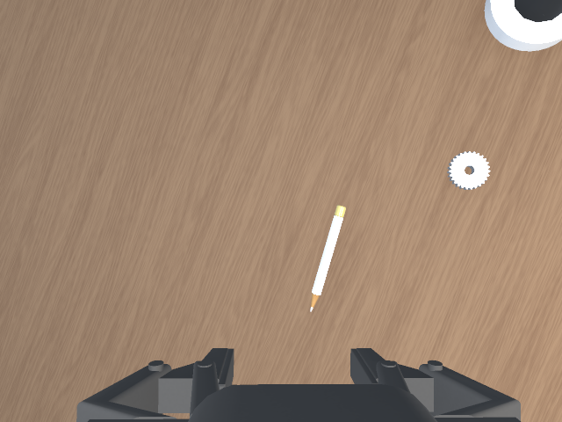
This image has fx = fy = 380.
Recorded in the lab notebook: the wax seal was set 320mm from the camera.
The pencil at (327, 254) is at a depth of 406mm.
